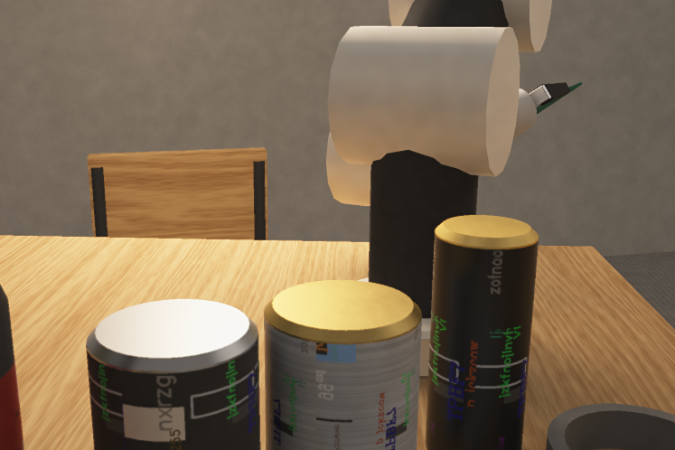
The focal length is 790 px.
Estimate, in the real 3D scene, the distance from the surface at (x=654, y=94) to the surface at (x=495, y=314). roughly 376 cm
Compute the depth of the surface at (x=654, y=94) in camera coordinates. Somewhere near 382 cm.
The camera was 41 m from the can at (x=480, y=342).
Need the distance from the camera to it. That 41 m doesn't fit this picture. I'd estimate 41 cm.
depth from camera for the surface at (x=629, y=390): Its depth is about 53 cm.
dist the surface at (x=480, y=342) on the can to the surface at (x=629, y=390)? Straight line: 18 cm.
